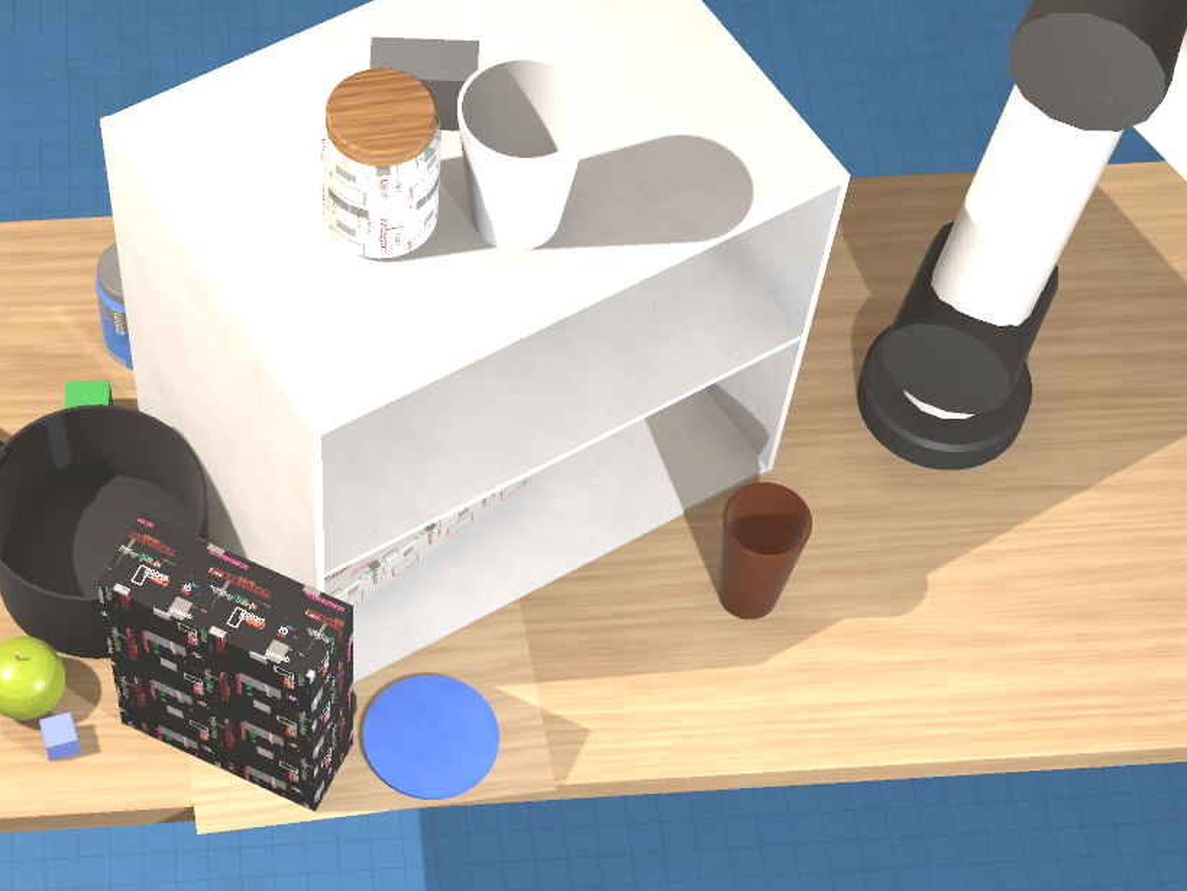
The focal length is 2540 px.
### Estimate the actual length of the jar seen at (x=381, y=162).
approximately 0.12m

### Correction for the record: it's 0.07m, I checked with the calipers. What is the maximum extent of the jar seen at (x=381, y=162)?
0.07m

